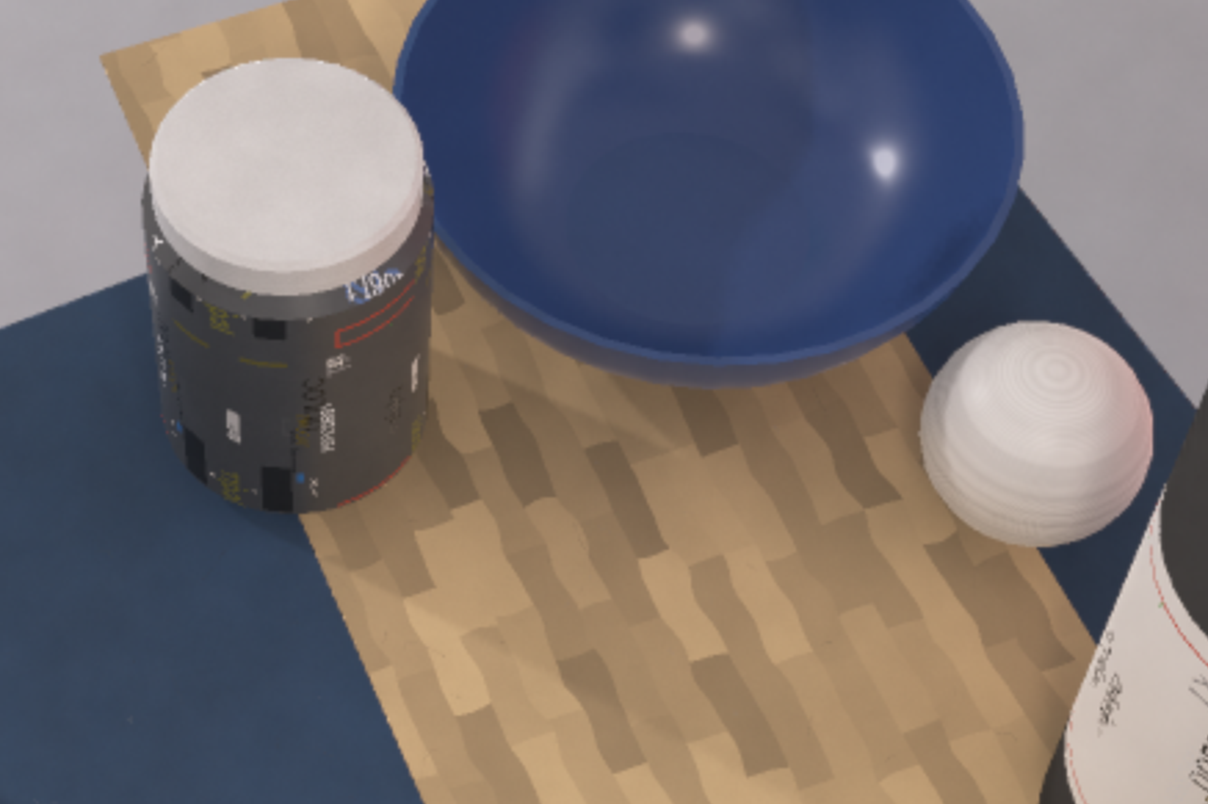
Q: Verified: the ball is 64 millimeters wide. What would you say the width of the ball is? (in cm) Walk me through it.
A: Real span ~ 6.4 cm (as stated)
So the width is 6.4 cm.
